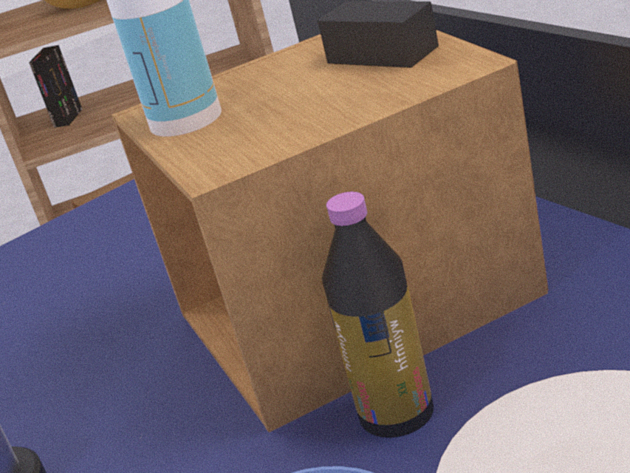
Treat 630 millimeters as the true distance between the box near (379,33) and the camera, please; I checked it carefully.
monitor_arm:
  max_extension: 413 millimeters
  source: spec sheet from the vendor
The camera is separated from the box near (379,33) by 630 millimeters.
